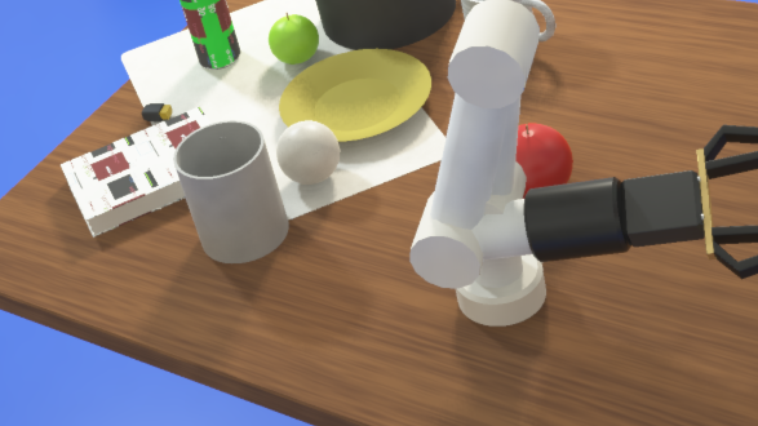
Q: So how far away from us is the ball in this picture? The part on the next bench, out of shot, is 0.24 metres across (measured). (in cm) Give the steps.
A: True size ≈ 6.4 cm
Endpoints: (276, 152), (338, 152)
Apparent size = 338 - 276 = 62 px
Focal length ≈ 1400 px
Distance from the camera = focal length * true size / apparent size = 1400 * 6.4 / 62 = 144.5 cm
